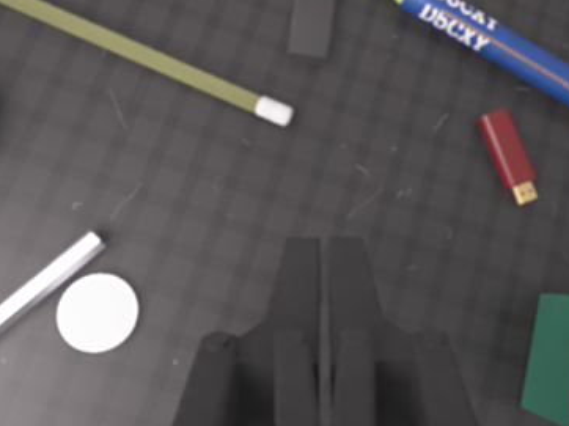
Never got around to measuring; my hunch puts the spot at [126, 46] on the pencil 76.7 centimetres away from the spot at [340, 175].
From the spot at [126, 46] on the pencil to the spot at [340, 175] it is 8.9 centimetres.
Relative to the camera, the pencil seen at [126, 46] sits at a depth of 19.2 centimetres.
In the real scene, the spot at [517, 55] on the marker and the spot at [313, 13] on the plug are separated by 8.1 centimetres, point to point.
